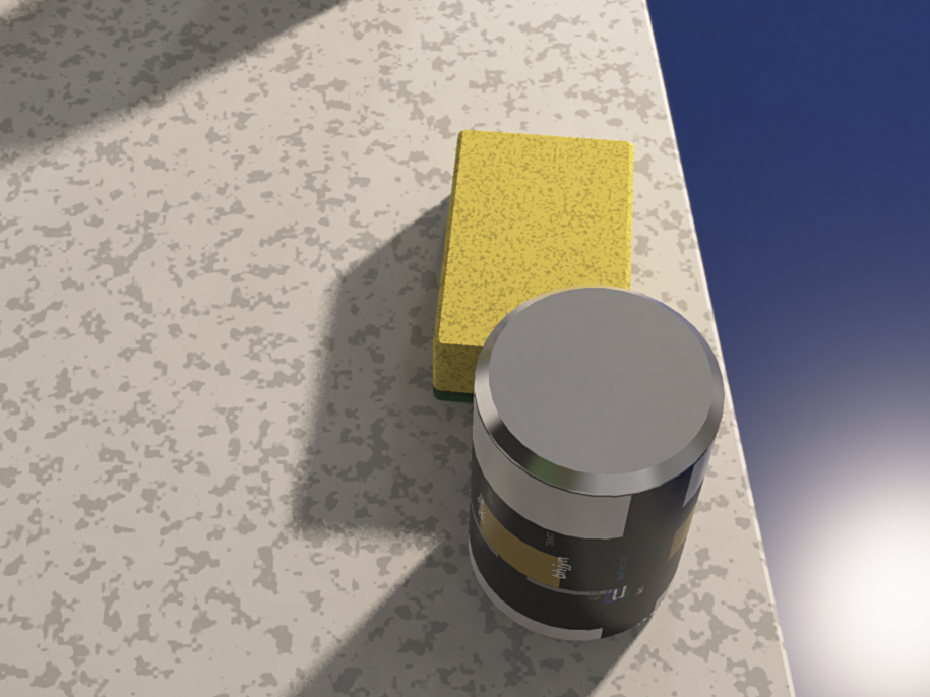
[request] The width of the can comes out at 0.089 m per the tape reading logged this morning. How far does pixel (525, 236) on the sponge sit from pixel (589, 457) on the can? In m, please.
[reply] I get 0.2 m.
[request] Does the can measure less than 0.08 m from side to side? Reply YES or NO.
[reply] NO
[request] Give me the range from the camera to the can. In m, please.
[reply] The depth is 0.526 m.
